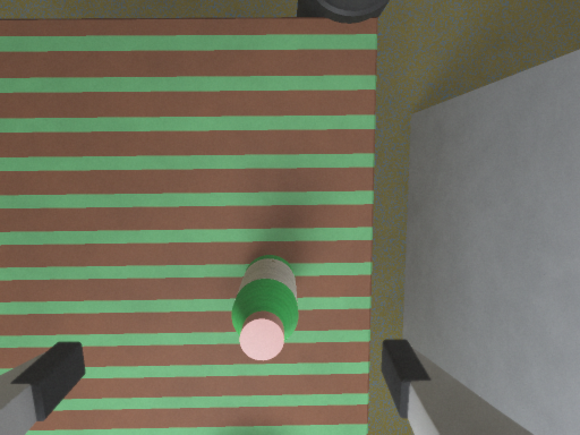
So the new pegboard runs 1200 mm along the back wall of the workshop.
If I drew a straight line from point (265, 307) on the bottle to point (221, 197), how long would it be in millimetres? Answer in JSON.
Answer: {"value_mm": 138}
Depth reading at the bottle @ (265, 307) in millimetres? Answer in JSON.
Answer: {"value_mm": 260}
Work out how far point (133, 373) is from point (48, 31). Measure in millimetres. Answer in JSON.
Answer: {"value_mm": 345}
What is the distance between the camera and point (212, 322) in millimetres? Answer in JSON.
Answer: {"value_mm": 376}
